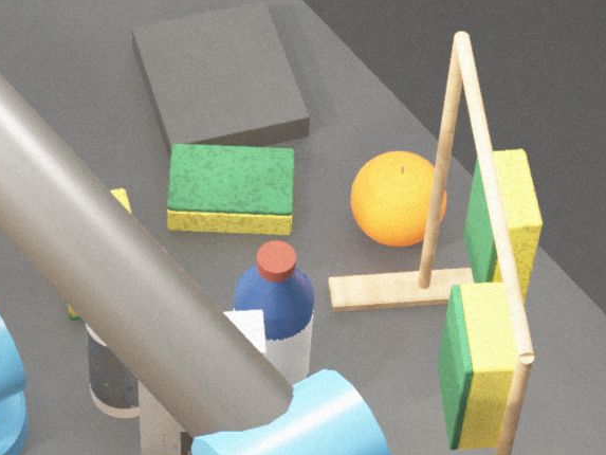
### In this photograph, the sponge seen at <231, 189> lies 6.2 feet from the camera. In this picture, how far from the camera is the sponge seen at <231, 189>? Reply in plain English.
According to the information above, 6.2 feet.

